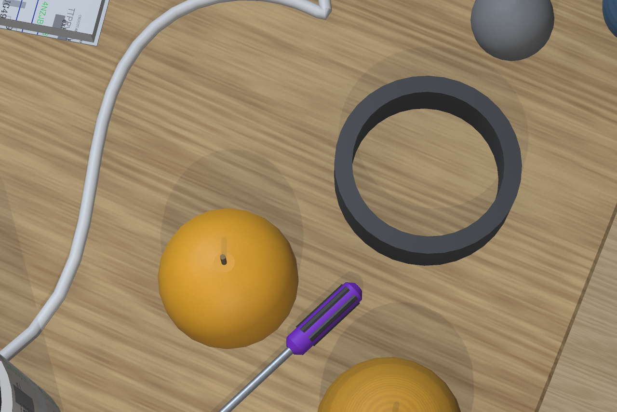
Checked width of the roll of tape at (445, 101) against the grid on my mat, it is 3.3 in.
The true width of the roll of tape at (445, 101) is 3.3 in.
